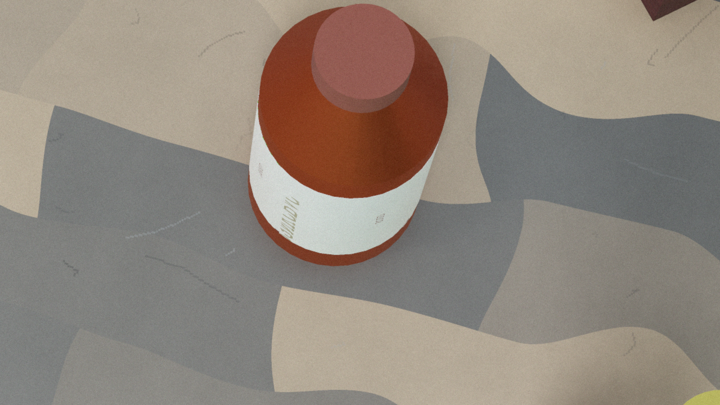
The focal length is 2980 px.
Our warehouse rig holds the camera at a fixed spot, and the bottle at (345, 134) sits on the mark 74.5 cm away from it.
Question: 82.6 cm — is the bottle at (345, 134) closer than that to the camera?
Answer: yes

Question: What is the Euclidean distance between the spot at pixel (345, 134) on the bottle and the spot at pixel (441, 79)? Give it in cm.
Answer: Straight line: 3.4 cm.

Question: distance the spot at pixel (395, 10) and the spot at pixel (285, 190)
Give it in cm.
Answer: 9.4 cm

